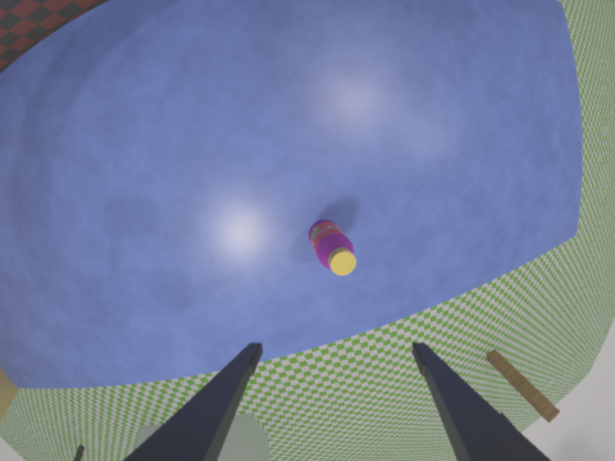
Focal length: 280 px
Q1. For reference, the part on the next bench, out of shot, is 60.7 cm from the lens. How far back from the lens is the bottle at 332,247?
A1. Its depth is about 33.1 cm.

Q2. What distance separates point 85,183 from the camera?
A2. It's 33.6 cm away.

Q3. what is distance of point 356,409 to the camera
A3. 157.7 cm, roughly.

